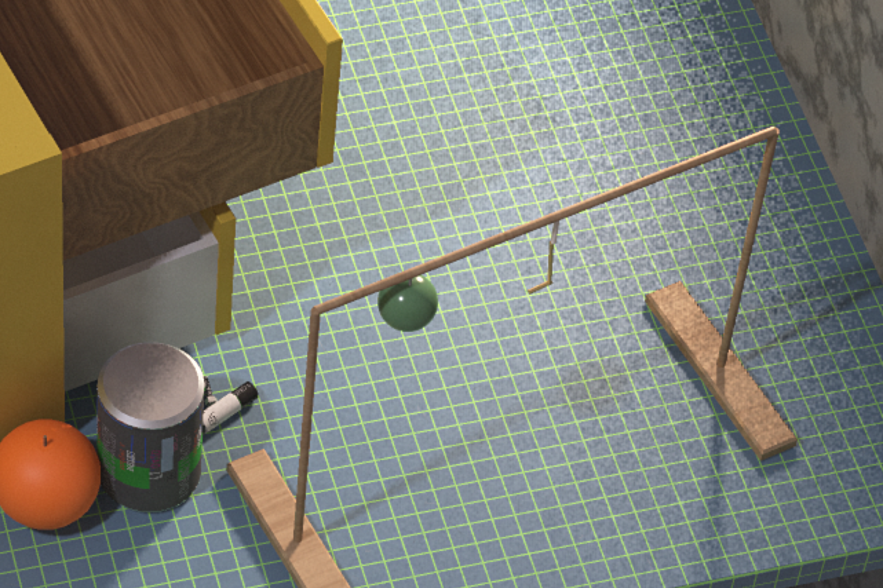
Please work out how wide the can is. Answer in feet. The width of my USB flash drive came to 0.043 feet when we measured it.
0.2 feet
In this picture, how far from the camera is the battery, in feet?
8.4 feet
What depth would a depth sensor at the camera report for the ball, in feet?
7.6 feet
